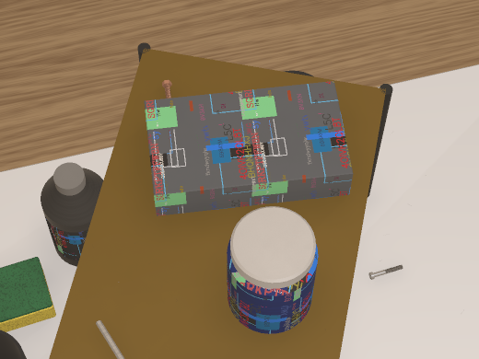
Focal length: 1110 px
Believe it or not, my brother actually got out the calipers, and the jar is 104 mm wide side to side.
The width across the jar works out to 104 mm.
